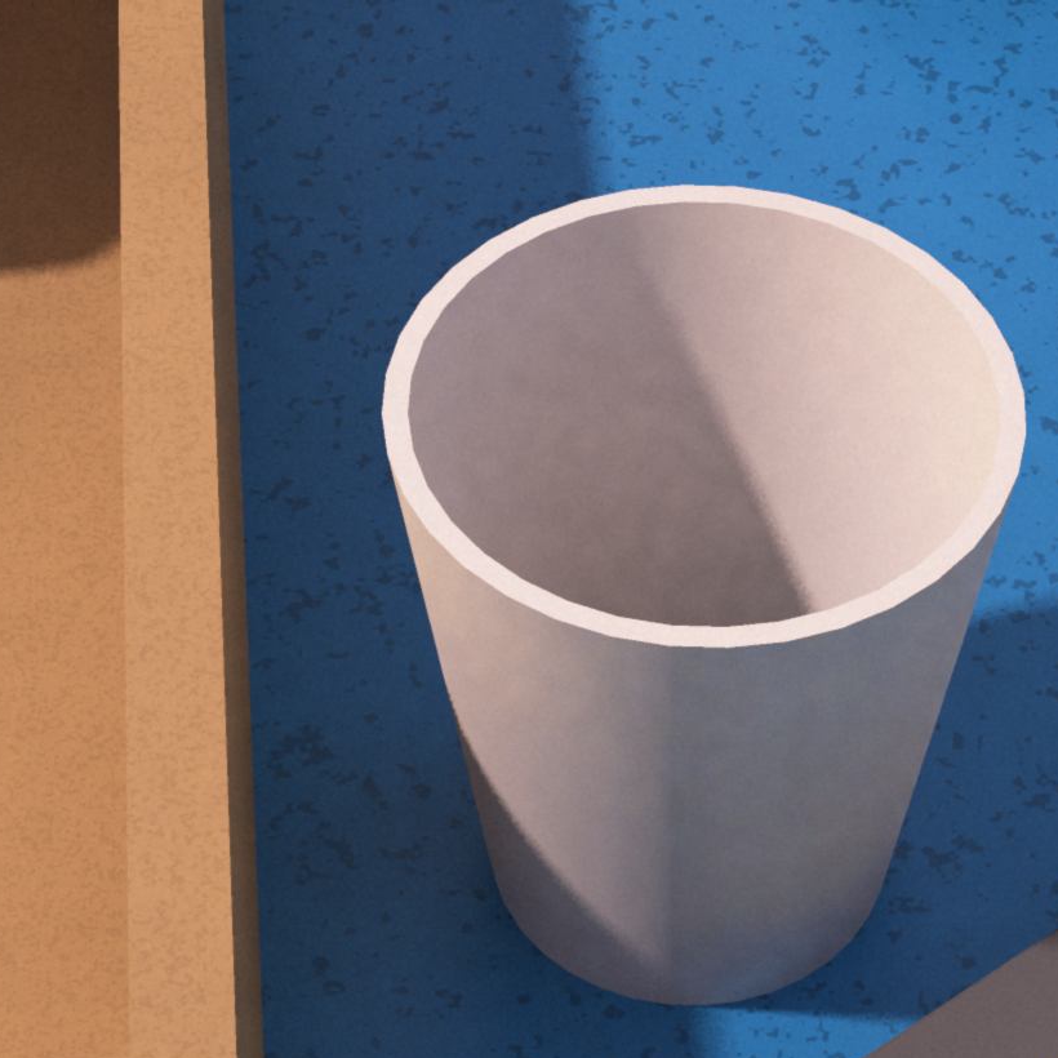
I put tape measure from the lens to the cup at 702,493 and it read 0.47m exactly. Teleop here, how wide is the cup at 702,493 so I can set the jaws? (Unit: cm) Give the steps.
Depth = 47.0 cm, as given
Opposite edges: (397, 491), (951, 674)
Size in pixels = sqrt((951 - 397)^2 + (674 - 491)^2) = 583 px
Focal length: about 3880 px
Actual size = depth * size in pixels / focal length = 47.0 * 583 / 3880 = 7.1 cm
